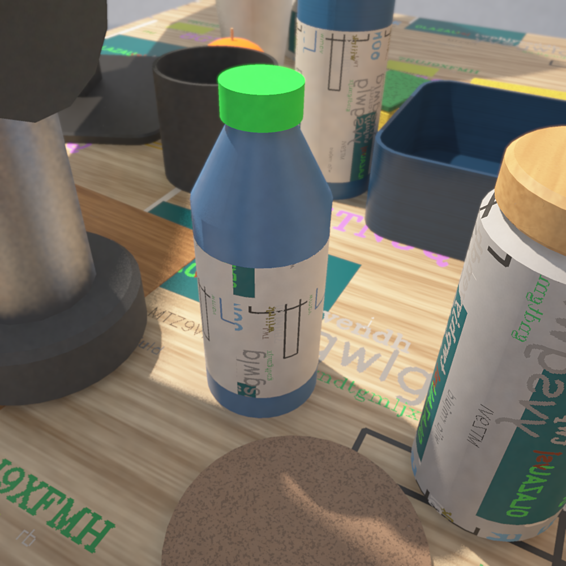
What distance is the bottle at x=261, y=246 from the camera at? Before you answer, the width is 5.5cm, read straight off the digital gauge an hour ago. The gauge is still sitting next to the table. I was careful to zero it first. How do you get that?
True span ≈ 5.5 cm (your figure)
Opposite edges: (193, 241), (329, 241)
Apparent span = 329 − 193 = 136 px
Focal length ≈ 560 px
Depth = focal length × true span / apparent span = 560 × 5.5 / 136 = 22.6 cm
